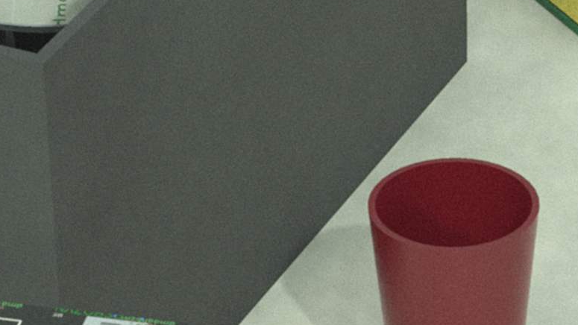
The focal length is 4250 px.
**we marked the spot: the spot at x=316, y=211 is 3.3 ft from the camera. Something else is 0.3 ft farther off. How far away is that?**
3.6 ft

